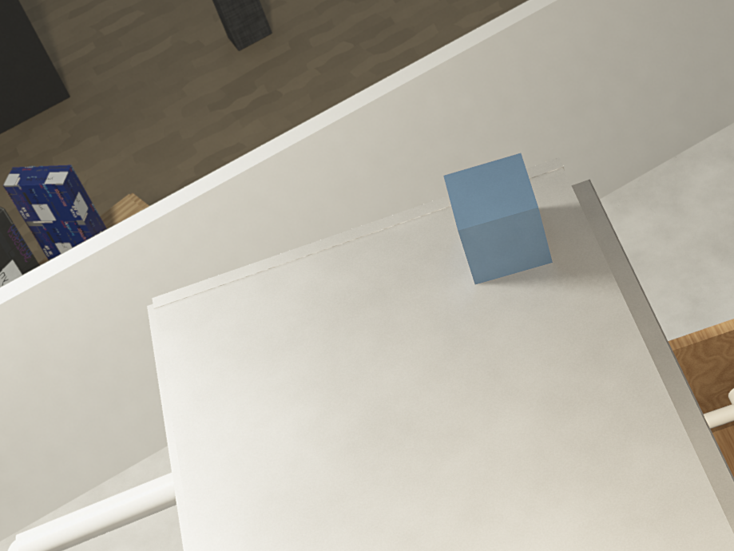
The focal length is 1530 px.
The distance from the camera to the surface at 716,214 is 63.7 inches.
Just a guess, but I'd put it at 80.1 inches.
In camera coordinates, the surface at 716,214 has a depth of 63.7 inches.
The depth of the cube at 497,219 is 28.9 inches.
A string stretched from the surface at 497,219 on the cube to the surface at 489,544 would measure 6.3 inches.
